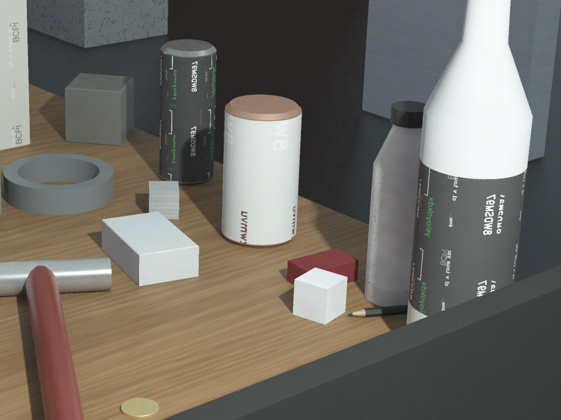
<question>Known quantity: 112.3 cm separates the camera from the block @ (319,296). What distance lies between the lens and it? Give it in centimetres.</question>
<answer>Depth: 112.3 cm.</answer>
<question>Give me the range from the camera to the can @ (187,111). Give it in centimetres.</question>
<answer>The camera is 138.4 cm from the can @ (187,111).</answer>
